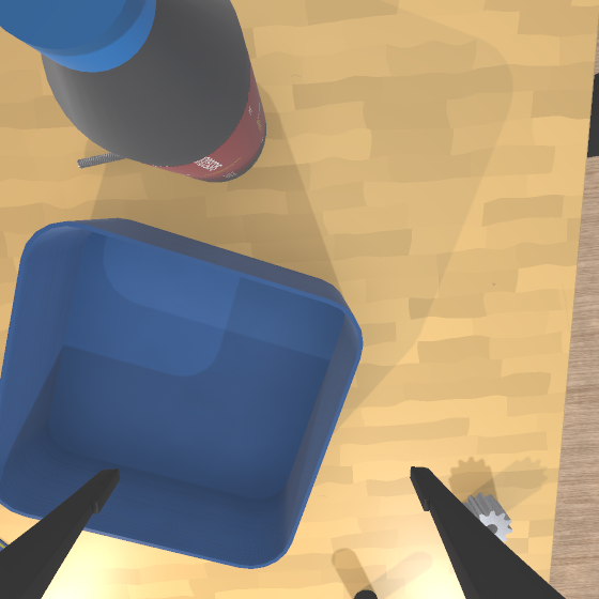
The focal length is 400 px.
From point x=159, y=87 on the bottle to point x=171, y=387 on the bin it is 0.198 m.
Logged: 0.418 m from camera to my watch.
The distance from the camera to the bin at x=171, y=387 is 0.258 m.
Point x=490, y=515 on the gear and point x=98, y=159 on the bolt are 0.327 m apart.
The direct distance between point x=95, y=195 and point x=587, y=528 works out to 1.504 m.
